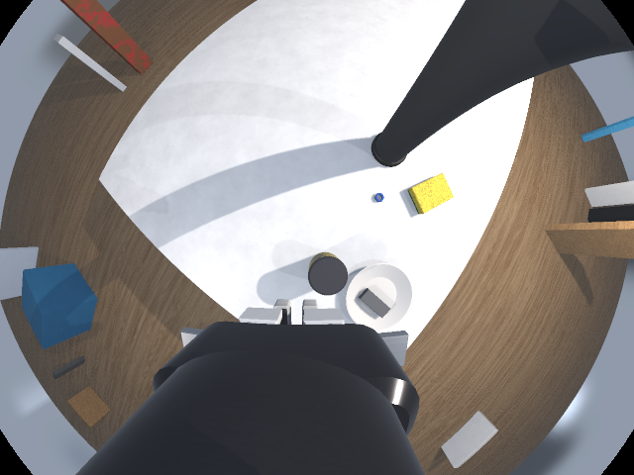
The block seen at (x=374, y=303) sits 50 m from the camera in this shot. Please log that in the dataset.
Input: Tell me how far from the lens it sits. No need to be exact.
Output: I think there's been a mix-up: it looks like 50 cm, not 50 m.
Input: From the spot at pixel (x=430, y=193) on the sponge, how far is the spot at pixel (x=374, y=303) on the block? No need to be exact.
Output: 29 cm.
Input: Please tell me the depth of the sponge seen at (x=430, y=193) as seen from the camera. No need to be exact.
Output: 50 cm.
